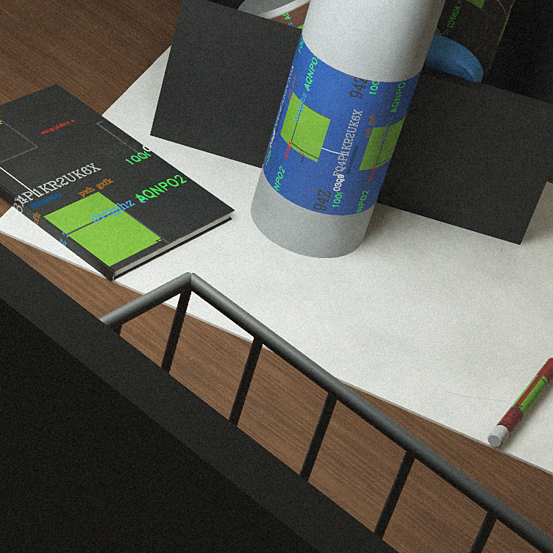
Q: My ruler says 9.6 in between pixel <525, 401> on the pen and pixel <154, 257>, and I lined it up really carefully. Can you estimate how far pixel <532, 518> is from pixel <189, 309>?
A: approx. 9.4 in
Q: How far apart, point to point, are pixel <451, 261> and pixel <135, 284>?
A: approx. 8.9 in
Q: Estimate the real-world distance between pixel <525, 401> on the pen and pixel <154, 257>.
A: 9.6 in
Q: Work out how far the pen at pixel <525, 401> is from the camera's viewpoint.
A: approx. 39.6 in
